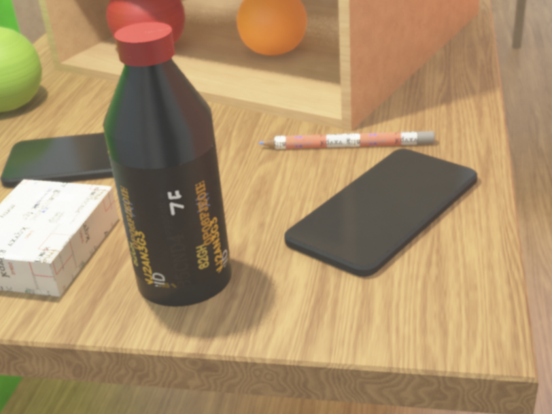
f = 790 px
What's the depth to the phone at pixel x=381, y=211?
The phone at pixel x=381, y=211 sits about 54.2 cm away.
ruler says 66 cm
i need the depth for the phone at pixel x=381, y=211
That's 66 cm.
